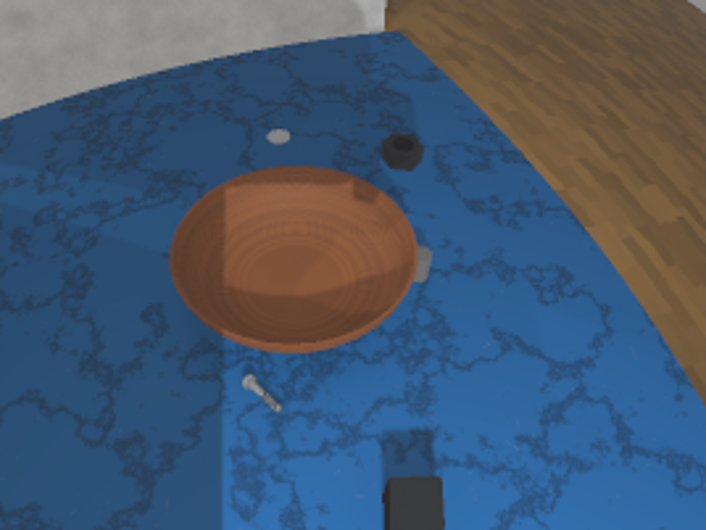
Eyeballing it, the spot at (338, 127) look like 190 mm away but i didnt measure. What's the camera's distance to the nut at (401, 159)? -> 577 mm
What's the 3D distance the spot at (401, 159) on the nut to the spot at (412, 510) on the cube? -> 365 mm
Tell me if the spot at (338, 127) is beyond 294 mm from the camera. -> yep
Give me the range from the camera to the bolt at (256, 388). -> 398 mm
